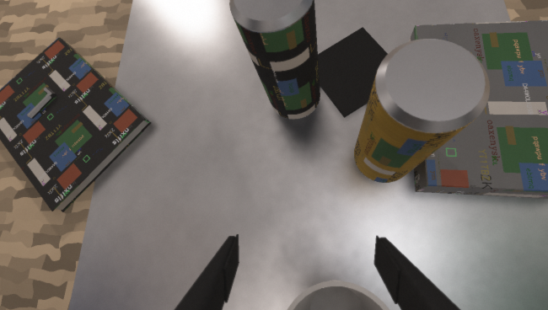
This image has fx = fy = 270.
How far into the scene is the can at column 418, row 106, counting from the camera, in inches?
5
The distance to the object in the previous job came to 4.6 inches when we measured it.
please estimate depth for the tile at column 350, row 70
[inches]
11
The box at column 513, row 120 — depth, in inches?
8
